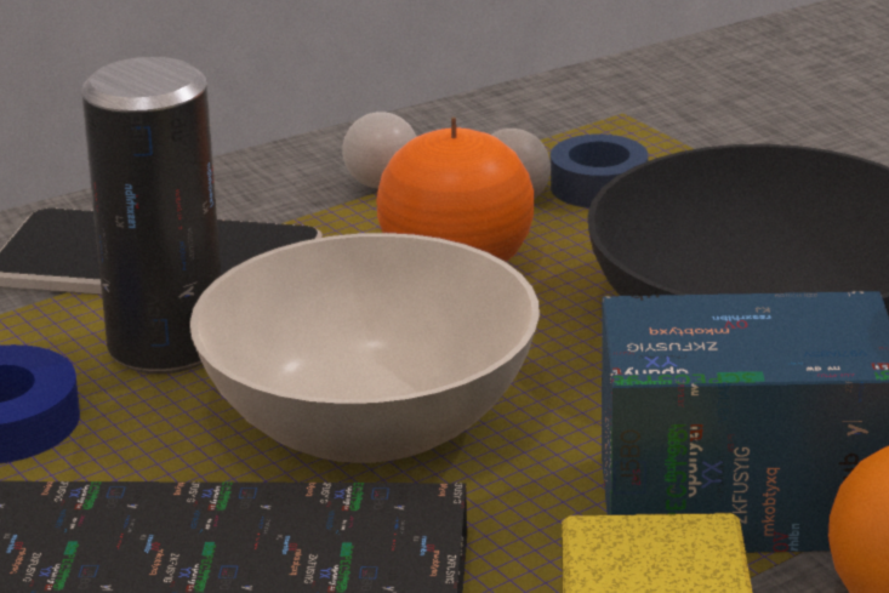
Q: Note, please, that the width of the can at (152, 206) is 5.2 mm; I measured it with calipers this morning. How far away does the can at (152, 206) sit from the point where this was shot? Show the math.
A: 5.2 mm can't be right, so I'll go by the picture.
Physical size ≈ 5.2 cm
Endpoints: (94, 220), (215, 210)
Size in the image = √((215 - 94)² + (220 - 210)²) = 121 px
Focal length ≈ 2170 px
Distance = focal length × physical size / size in the image = 2170 × 5.2 / 121 = 93.3 cm
